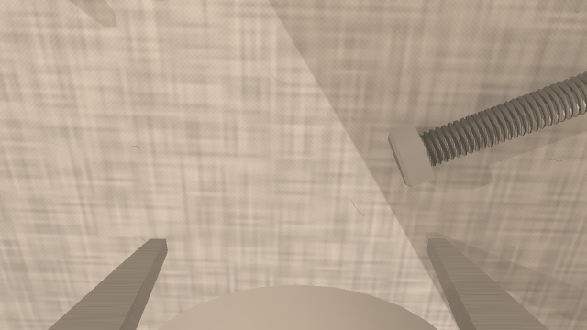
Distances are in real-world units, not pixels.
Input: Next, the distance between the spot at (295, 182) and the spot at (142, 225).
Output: 8.1 cm.
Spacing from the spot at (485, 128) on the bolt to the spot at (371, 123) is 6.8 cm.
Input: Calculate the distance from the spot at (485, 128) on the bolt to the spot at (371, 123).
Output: 6.8 cm.
